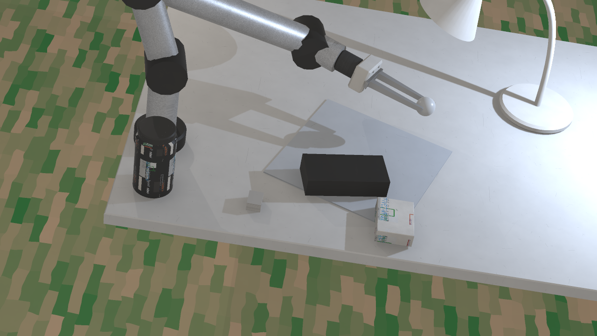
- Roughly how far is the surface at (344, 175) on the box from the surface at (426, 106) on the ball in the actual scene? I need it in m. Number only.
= 0.22
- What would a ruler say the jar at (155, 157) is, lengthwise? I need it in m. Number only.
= 0.15
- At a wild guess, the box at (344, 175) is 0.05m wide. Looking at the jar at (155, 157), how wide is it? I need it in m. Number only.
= 0.07
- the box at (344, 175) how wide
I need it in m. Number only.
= 0.08
